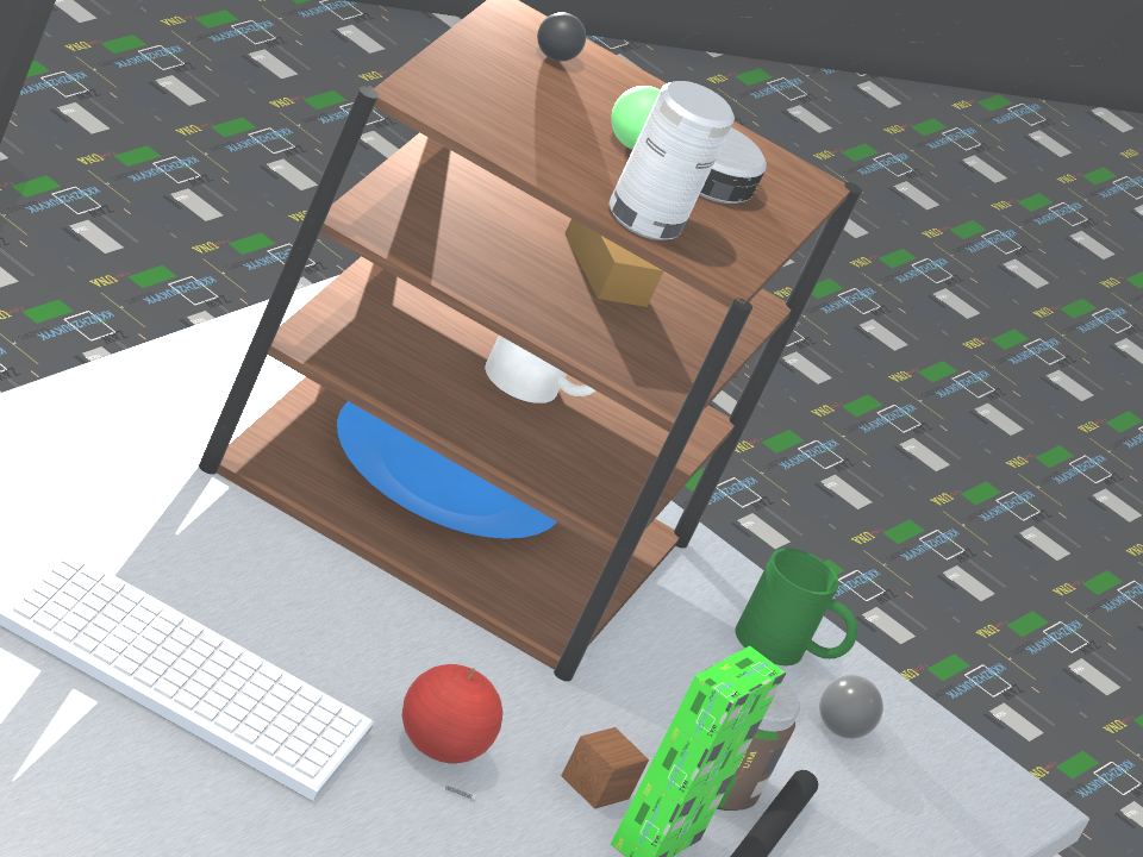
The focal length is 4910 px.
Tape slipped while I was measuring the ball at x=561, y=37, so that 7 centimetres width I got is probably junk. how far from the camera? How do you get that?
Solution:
Real size ≈ 4.1 cm
Endpoints: (544, 53), (578, 20)
Size in pixels = √((578 - 544)² + (53 - 20)²) = 47 px
Depth = focal length · real size / size in pixels = 4910 · 4.1 / 47 = 428.3 cm
